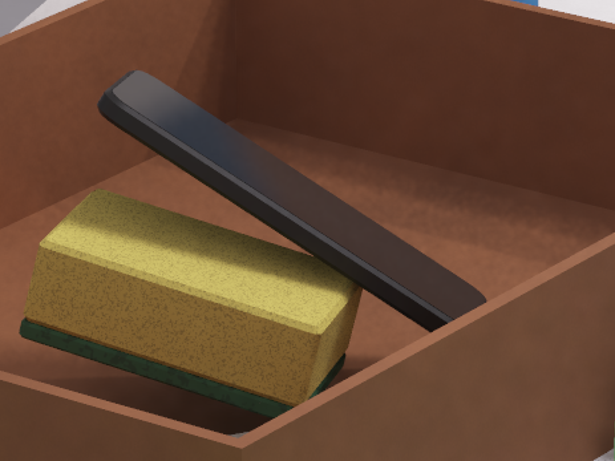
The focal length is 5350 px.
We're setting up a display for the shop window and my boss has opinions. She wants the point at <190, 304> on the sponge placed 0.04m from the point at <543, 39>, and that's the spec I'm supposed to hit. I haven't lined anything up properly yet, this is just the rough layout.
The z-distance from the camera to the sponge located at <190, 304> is 1.78m.
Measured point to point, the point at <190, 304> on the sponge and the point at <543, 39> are 0.28m apart.
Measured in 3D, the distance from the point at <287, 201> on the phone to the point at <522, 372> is 0.12m.
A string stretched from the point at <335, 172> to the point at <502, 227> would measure 0.09m.
